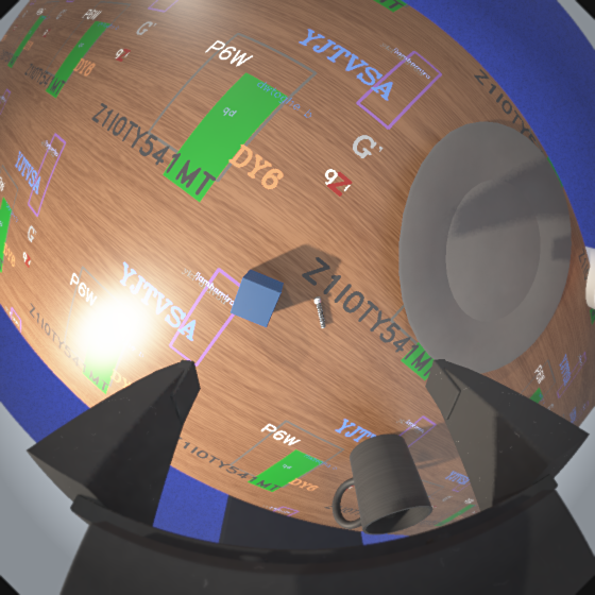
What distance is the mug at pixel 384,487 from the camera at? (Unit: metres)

0.18

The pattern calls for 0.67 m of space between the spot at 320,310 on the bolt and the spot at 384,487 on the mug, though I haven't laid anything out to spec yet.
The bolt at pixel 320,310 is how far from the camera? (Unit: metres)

0.19

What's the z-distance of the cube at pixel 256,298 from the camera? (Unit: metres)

0.17

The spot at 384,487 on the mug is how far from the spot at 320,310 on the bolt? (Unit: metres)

0.18

